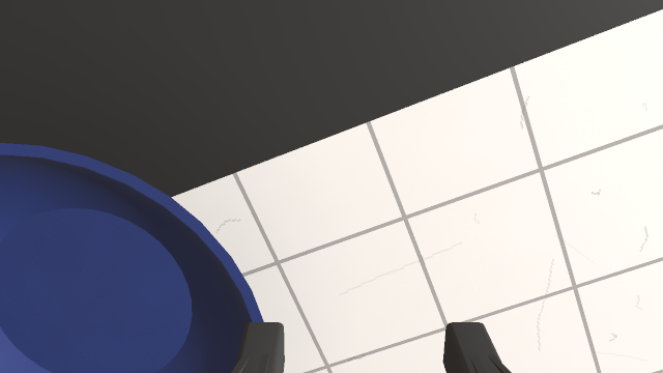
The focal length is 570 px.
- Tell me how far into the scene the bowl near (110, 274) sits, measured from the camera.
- Approx. 18 cm
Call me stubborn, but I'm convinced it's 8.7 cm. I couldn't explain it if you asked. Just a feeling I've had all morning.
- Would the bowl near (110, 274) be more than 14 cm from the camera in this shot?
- Yes
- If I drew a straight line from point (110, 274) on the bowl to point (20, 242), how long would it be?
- Approx. 2.9 cm
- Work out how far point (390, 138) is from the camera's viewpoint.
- Approx. 16.7 cm
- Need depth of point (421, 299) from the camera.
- Approx. 18.6 cm
